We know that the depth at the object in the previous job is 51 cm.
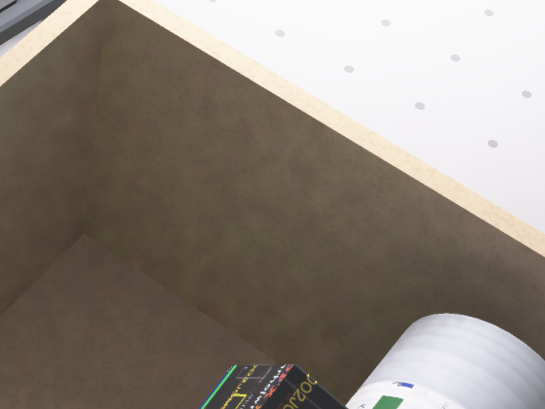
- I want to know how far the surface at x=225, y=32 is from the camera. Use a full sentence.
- The surface at x=225, y=32 has a depth from the camera of 89.8 cm.
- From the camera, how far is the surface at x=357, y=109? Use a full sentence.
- The surface at x=357, y=109 has a depth from the camera of 87.7 cm.
